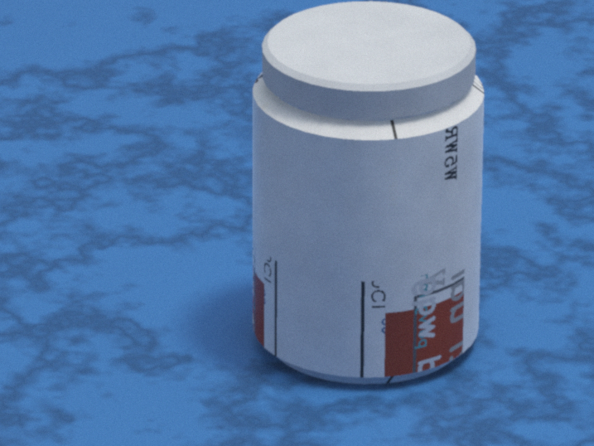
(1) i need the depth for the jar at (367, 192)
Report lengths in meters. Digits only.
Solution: 1.75
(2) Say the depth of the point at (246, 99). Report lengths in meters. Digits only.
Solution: 2.02
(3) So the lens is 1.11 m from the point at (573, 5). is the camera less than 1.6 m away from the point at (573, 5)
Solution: yes
